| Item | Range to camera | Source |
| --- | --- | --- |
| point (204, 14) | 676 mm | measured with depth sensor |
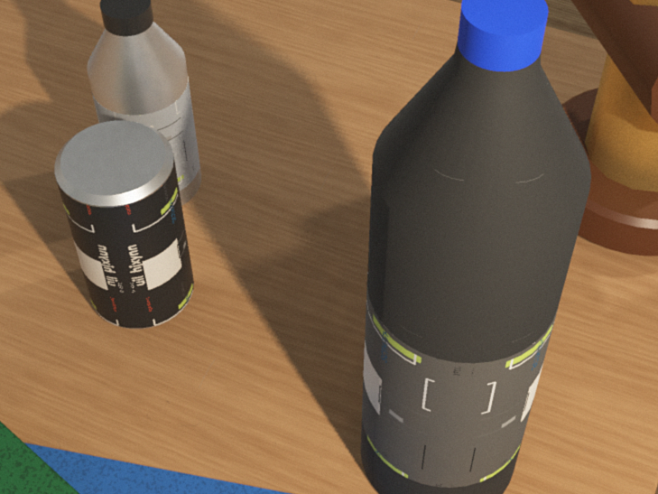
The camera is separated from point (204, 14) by 676 mm.
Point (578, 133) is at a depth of 569 mm.
